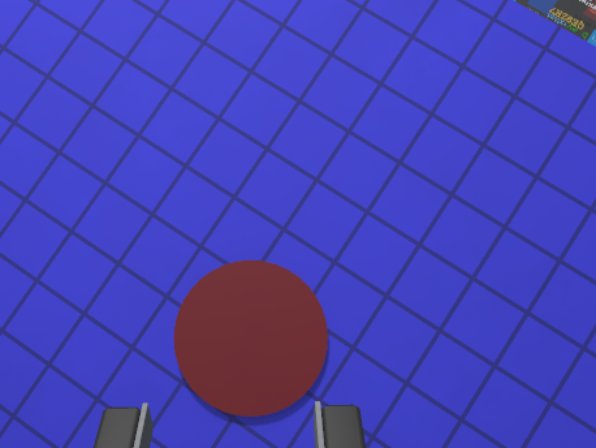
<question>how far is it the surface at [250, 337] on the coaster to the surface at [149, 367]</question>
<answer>around 72 mm</answer>
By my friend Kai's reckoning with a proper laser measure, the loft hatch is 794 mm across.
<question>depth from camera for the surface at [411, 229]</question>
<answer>around 390 mm</answer>
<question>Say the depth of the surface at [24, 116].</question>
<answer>around 406 mm</answer>
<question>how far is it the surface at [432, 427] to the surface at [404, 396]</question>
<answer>around 26 mm</answer>
